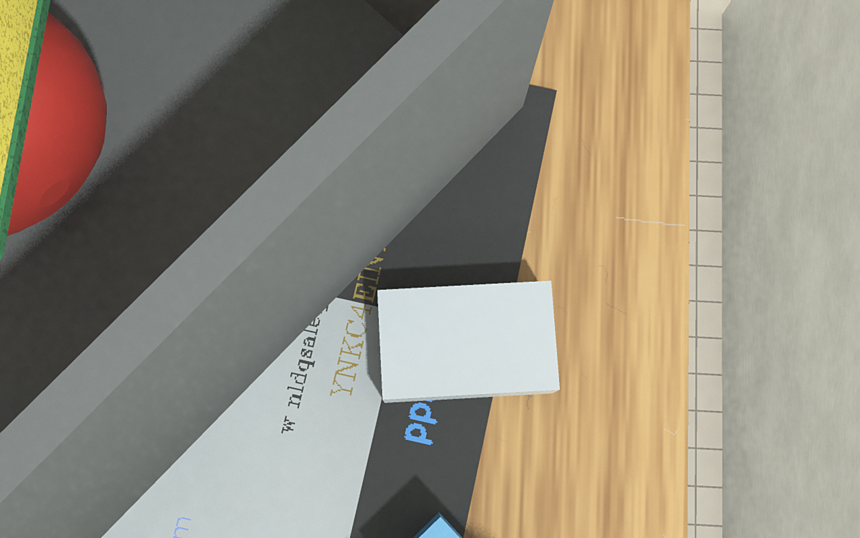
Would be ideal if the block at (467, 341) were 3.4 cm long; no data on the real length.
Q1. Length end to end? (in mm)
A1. 55 mm

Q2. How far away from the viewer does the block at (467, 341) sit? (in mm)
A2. 318 mm

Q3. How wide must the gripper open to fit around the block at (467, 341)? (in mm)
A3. 35 mm

